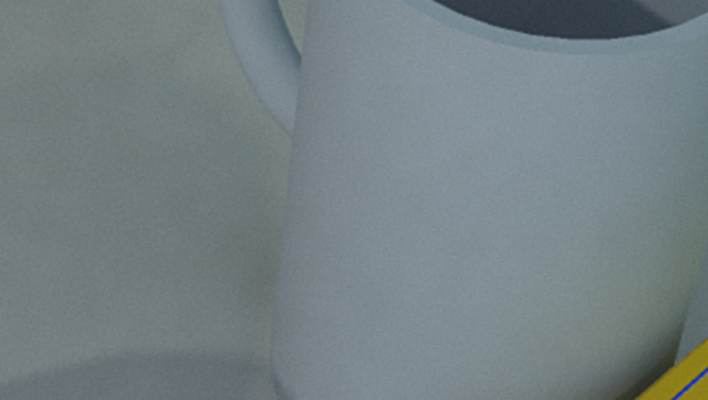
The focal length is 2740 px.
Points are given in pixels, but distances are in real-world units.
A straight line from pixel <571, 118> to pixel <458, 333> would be 5 centimetres long.
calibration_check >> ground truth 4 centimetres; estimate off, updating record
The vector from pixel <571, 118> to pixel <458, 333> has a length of 4 centimetres.
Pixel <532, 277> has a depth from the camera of 34 centimetres.
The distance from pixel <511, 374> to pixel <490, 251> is 2 centimetres.
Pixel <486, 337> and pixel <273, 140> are 8 centimetres apart.
